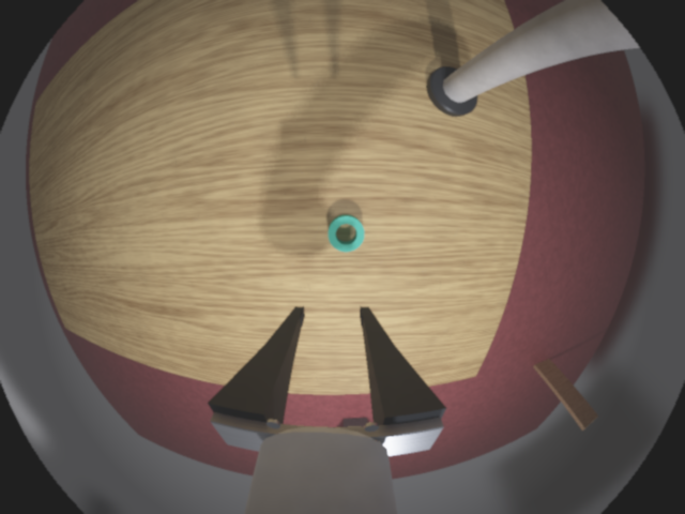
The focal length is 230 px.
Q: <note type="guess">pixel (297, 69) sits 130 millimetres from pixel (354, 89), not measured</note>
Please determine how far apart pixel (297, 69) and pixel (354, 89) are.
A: about 98 millimetres
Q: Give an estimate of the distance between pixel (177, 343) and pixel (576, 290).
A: about 2857 millimetres
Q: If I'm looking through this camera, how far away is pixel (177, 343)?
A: about 425 millimetres
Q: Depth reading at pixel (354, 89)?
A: about 277 millimetres
